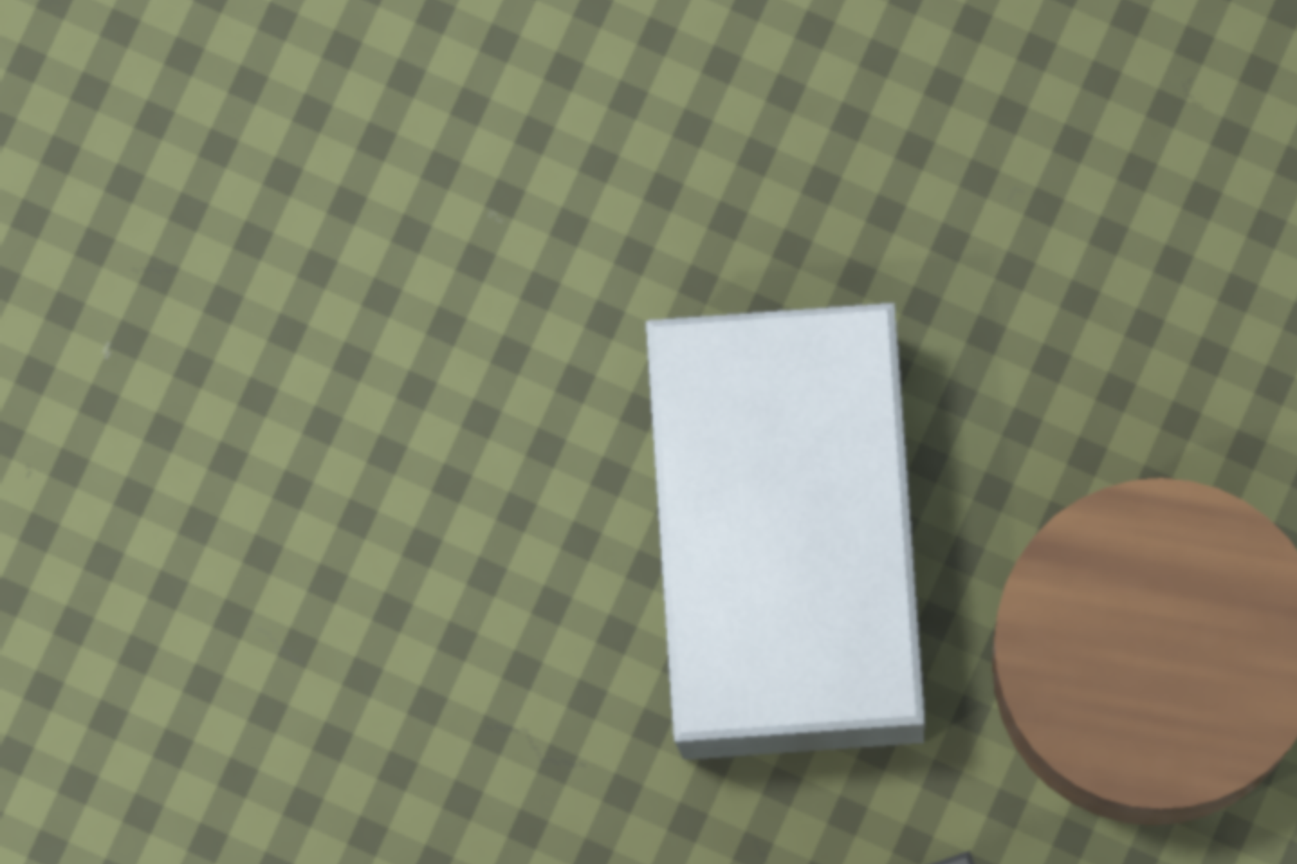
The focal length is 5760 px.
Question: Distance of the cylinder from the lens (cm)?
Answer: Roughly 76.9 centimetres.

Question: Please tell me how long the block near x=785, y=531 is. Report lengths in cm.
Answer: Roughly 6 centimetres.

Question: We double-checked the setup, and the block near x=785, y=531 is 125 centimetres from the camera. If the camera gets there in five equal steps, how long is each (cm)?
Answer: 25 centimetres.

